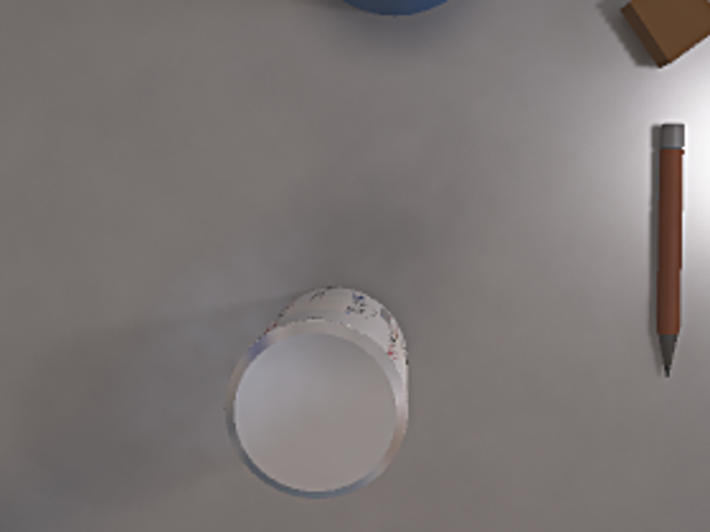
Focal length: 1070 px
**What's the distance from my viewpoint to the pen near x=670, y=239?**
Depth: 0.48m.

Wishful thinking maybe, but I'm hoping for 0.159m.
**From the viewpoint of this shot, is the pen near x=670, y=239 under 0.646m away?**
yes

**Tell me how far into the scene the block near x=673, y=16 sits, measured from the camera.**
It's 0.462m away.

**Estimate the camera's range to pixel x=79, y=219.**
Pixel x=79, y=219 sits about 0.502m away.

